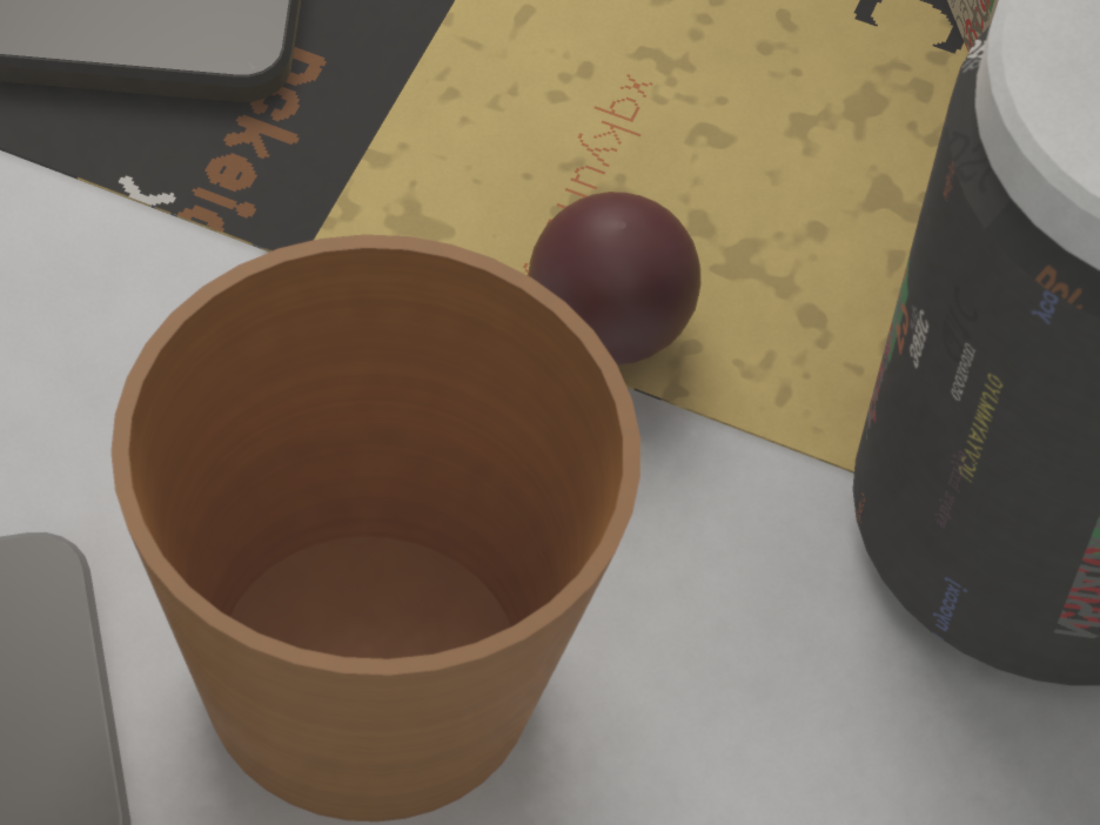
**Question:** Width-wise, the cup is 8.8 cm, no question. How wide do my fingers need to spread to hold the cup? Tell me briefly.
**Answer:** Based on your figure, 8.8 cm.

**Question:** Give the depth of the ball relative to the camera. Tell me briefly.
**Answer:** That's 62.3 cm.

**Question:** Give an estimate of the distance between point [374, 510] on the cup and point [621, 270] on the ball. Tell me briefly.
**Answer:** I get 6.8 cm.

